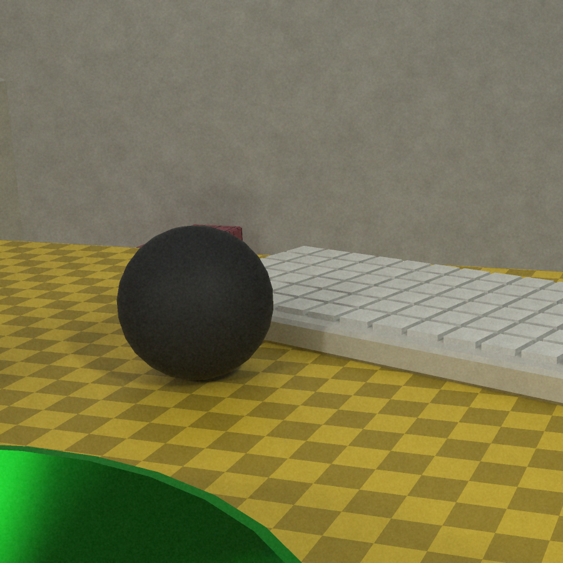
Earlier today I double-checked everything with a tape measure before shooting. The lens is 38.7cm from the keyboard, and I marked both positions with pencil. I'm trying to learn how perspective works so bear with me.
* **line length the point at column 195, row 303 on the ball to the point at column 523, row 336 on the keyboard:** 12cm
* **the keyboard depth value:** 38.7cm
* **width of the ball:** 5.5cm
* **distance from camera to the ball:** 36cm
